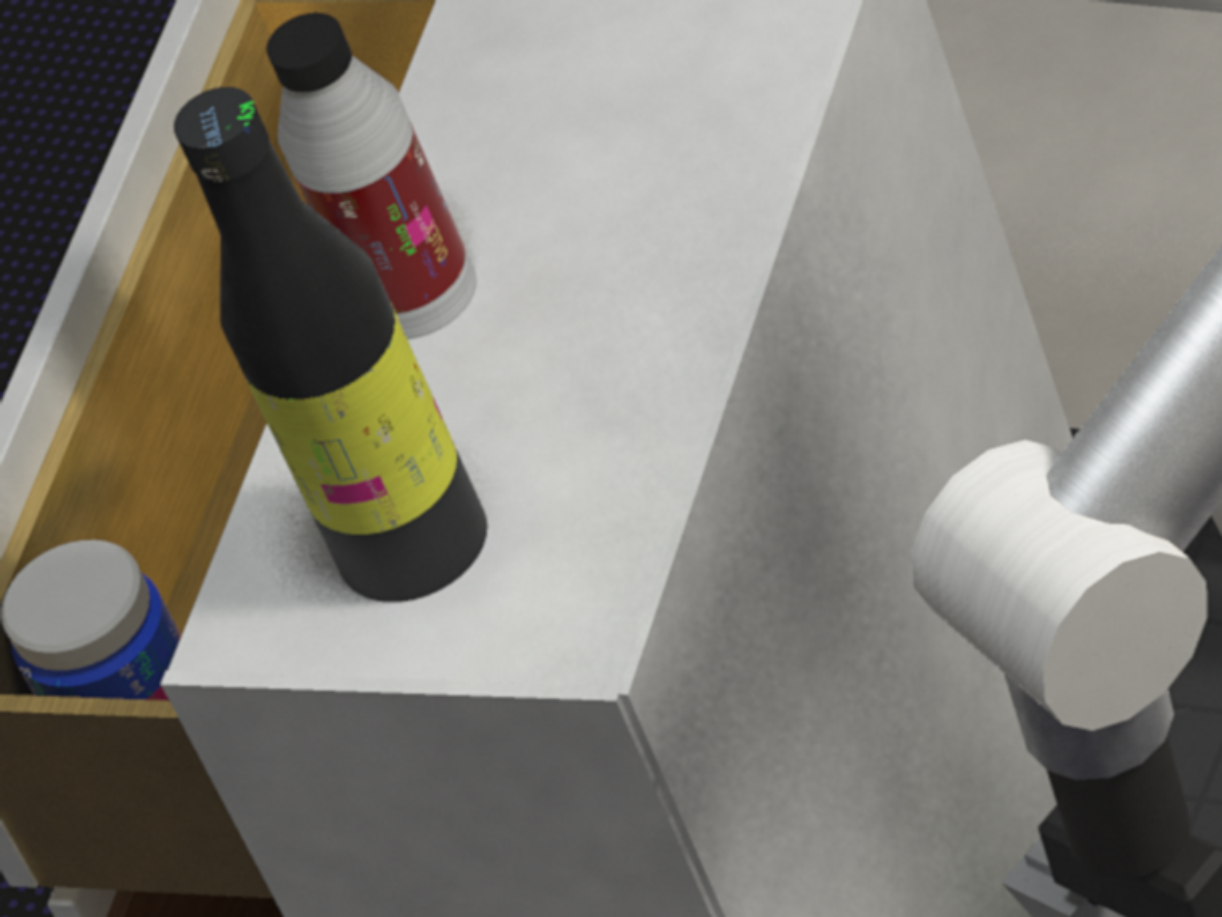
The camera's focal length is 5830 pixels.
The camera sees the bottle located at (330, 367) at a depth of 2.11m.
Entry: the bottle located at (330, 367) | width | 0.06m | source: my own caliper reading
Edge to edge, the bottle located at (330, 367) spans 0.06m.
